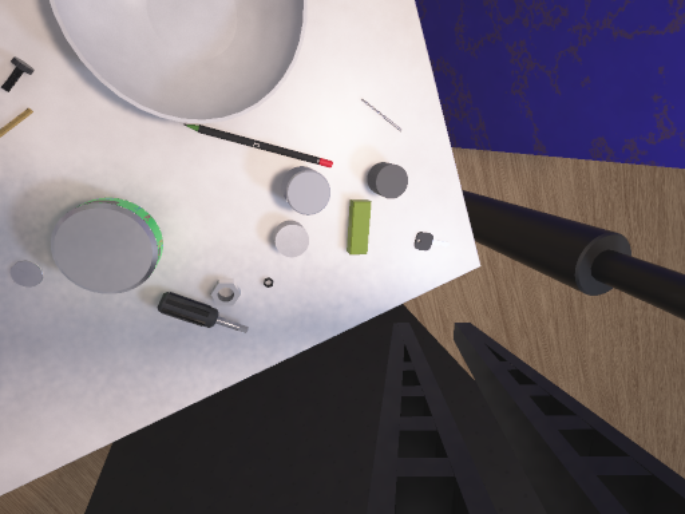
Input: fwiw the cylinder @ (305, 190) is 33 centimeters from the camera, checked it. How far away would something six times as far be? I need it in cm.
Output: 198 centimeters
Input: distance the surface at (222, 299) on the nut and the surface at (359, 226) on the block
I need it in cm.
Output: 14.9 centimeters
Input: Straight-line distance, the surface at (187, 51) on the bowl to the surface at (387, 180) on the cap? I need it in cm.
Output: 19.4 centimeters
